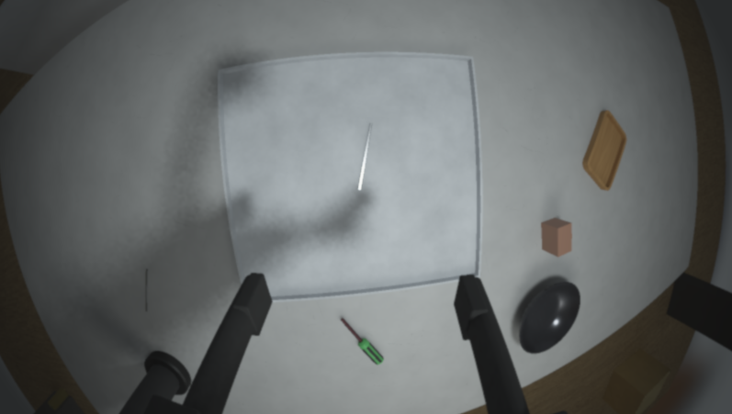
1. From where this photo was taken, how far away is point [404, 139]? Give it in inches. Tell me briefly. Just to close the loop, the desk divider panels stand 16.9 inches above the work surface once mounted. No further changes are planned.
Approximately 12.9 inches.
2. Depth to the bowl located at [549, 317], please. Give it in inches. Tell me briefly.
15.9 inches or so.
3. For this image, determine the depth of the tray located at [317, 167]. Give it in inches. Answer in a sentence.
It's about 12.7 inches away.
